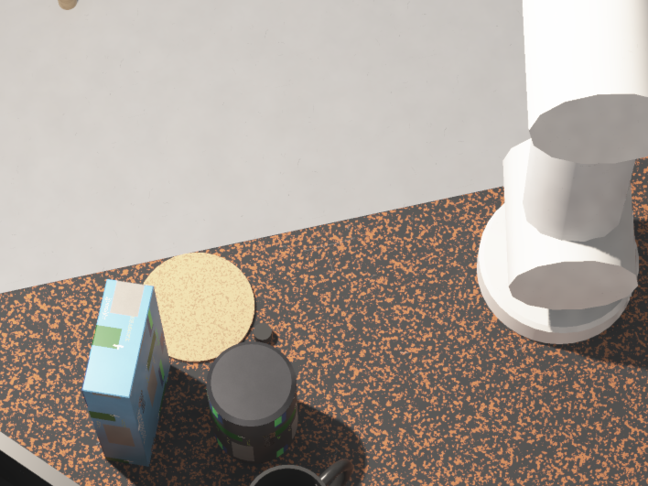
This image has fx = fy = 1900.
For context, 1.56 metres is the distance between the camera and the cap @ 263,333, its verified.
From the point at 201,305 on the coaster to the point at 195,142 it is 1.02 metres.
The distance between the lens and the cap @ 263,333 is 1.56 metres.
